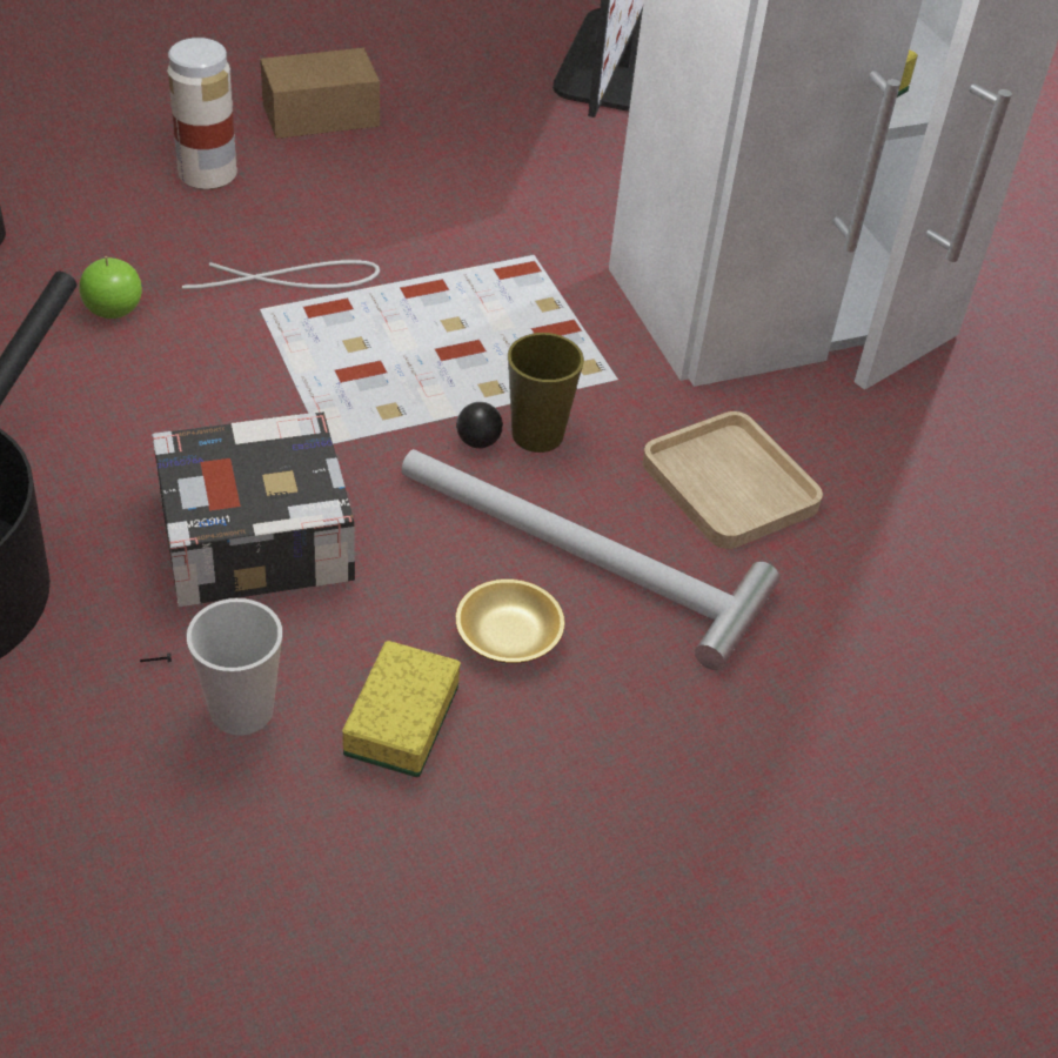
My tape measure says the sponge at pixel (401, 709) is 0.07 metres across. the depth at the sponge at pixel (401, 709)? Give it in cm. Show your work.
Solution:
True size = 7.0 cm (as stated)
Edge pixels: (361, 691), (441, 725)
Apparent size = √((441 - 361)² + (725 - 691)²) = 87 px
Focal length ≈ 1600 px
Depth = focal length × true size / apparent size = 1600 × 7.0 / 87 = 128.7 cm
